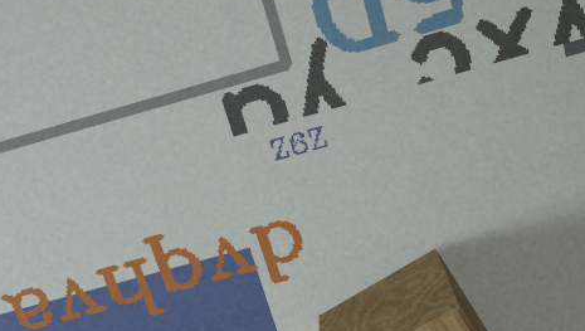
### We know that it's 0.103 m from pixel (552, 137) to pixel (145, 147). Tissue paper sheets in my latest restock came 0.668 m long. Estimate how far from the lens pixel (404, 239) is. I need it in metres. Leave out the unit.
0.193

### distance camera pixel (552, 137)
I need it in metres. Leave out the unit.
0.185

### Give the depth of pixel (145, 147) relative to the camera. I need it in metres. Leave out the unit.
0.189

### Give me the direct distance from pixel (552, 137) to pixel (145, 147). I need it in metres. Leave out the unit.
0.103

